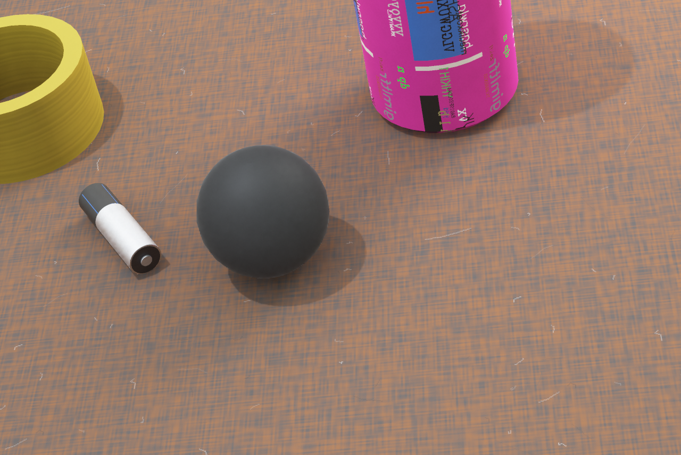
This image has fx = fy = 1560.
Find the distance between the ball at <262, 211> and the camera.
approximately 74.8 centimetres

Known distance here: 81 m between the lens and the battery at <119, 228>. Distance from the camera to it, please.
81 m can't be right. It looks like about 81.4 centimetres.

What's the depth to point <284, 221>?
approximately 75.1 centimetres

